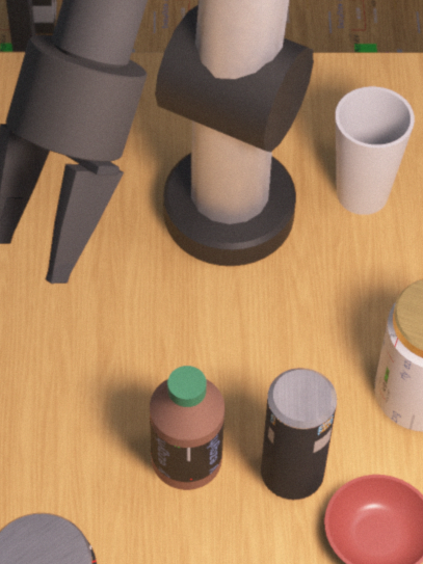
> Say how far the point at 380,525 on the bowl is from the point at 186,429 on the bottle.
18.8 centimetres
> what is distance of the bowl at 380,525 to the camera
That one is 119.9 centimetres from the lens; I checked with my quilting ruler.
Based on your figure, 119.9 centimetres.
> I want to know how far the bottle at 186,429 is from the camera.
114.3 centimetres from the camera.
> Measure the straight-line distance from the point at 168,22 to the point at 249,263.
Straight line: 138.3 centimetres.
